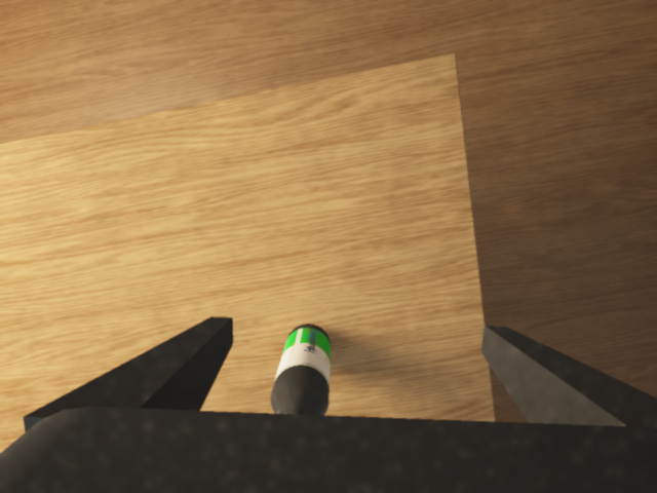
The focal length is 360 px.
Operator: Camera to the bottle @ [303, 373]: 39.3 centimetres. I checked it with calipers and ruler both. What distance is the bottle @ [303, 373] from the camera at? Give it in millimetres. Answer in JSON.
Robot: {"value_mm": 393}
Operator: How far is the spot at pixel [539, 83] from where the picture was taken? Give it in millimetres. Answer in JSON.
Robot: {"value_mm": 1085}
